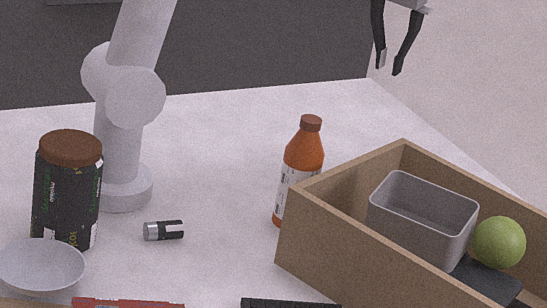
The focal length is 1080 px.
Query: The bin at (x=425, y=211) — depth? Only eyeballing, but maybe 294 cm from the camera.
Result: About 147 cm.
